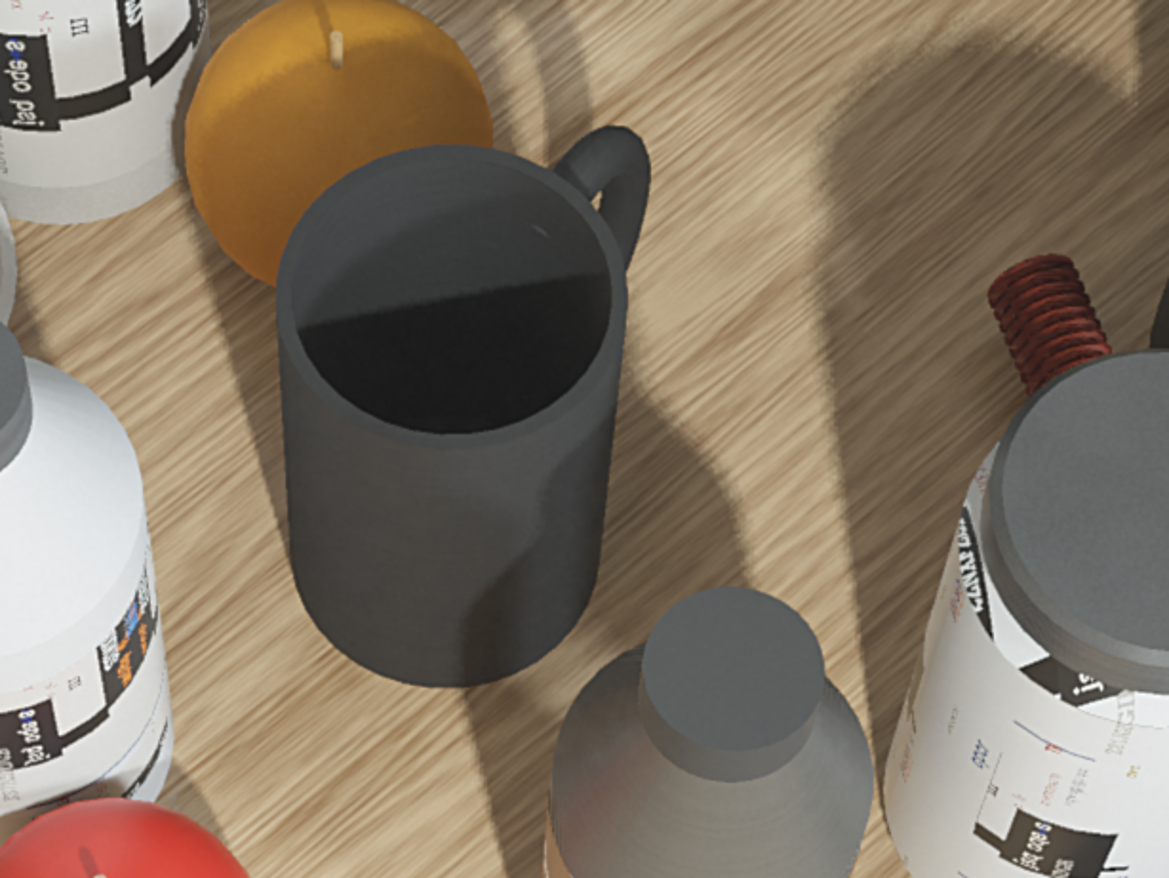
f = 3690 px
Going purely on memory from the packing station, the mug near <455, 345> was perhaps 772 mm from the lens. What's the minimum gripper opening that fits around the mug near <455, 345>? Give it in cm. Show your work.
Depth ≈ 68.9 cm
Edges: (281, 374), (613, 418)
Apparent span = √((613 − 281)² + (418 − 374)²) = 335 px
Physical span = depth × apparent span / focal length = 68.9 × 335 / 3690 = 6.3 cm
